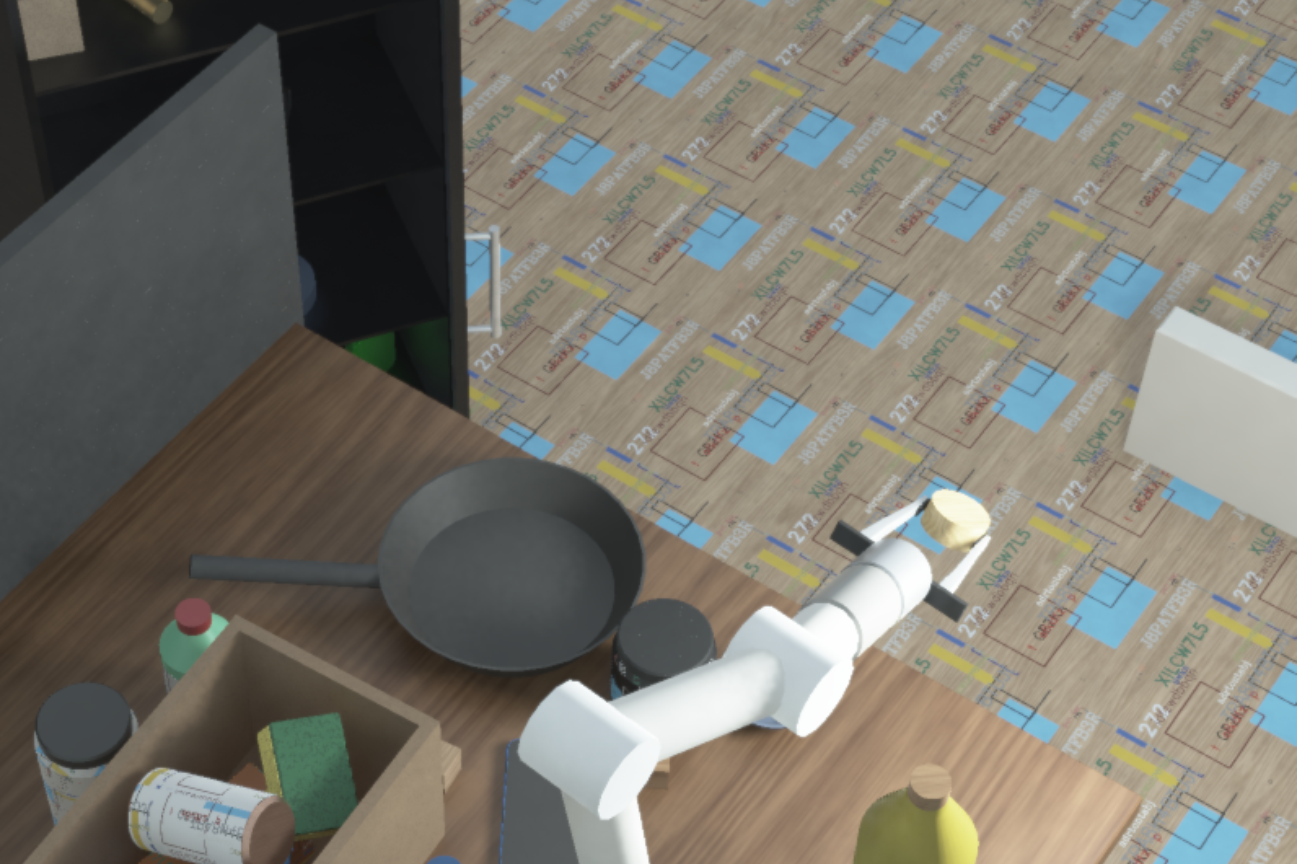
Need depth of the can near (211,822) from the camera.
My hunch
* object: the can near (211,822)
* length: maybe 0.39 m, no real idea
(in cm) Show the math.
True span ≈ 13.3 cm
Edge pixels: (129, 802), (291, 843)
Span in the image = √((291 - 129)² + (843 - 802)²) = 167 px
Focal length ≈ 2660 px
Distance from the camera = focal length × true span / span in the image = 2660 × 13.3 / 167 = 211.8 cm
